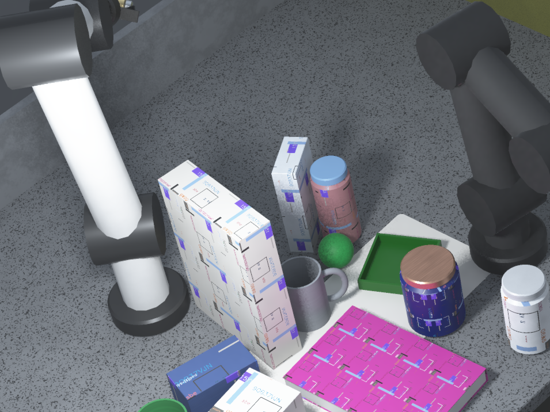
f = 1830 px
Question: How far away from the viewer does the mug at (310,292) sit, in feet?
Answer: about 9 feet

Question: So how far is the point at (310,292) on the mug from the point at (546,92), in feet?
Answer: about 2.1 feet

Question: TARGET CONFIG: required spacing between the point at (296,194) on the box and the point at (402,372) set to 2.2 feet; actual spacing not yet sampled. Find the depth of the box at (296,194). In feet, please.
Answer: about 9.4 feet

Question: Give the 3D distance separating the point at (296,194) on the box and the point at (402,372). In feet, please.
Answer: about 1.1 feet

